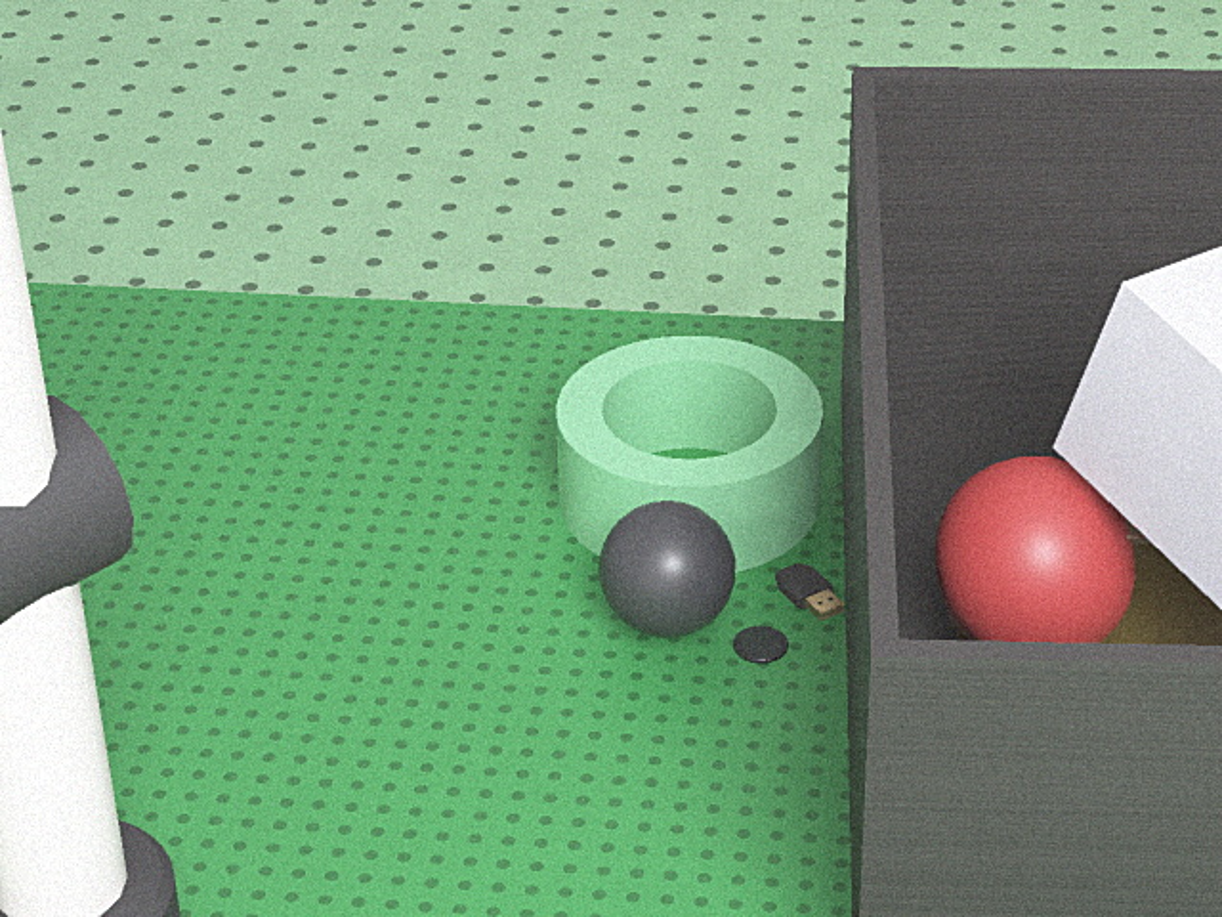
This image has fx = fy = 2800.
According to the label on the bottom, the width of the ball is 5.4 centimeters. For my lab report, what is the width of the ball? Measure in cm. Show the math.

Actual size ≈ 5.4 cm (your figure)
So the width is 5.4 cm.
